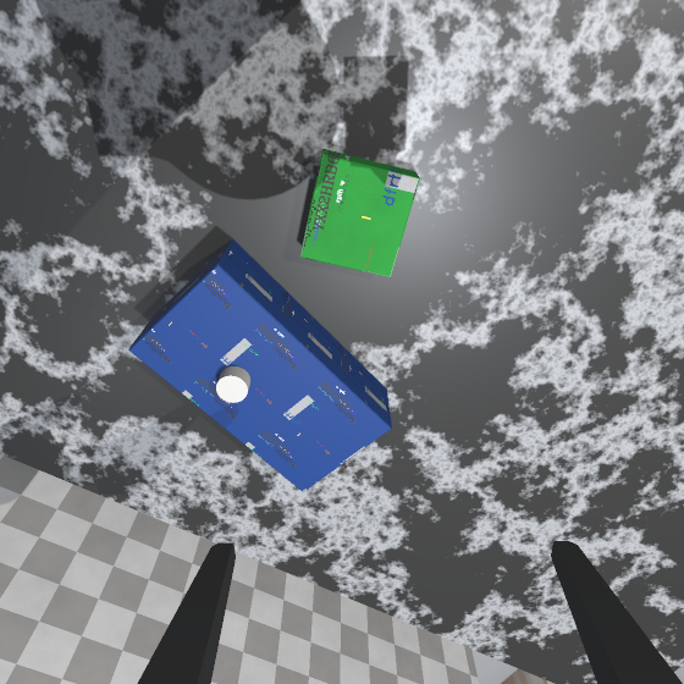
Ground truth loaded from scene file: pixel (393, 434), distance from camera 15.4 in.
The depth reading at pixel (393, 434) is 15.4 in.
